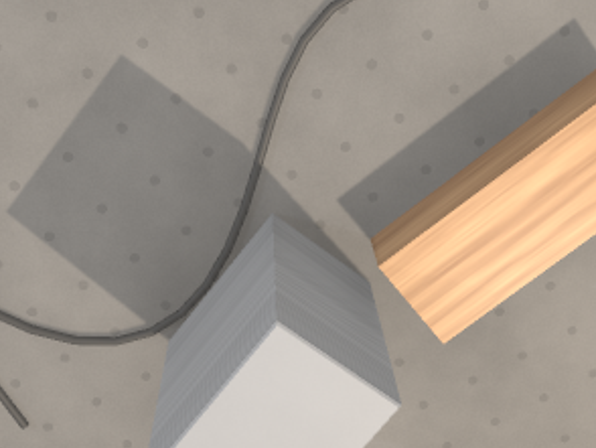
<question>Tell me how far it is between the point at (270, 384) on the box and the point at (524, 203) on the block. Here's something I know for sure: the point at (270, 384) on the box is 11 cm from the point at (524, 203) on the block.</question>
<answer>11 cm</answer>
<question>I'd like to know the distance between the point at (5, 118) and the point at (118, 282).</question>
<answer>Approx. 6.8 cm</answer>
